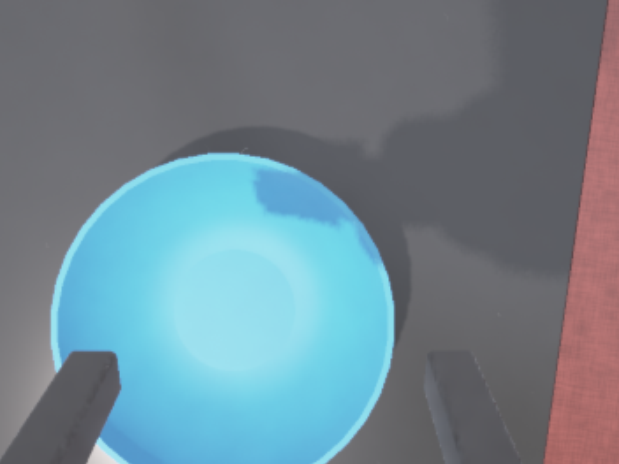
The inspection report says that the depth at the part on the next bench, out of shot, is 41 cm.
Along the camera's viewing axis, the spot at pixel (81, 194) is 32 cm out.
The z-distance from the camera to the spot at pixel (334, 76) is 32 cm.
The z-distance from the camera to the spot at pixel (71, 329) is 29 cm.
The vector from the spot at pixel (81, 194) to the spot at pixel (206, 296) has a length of 9 cm.
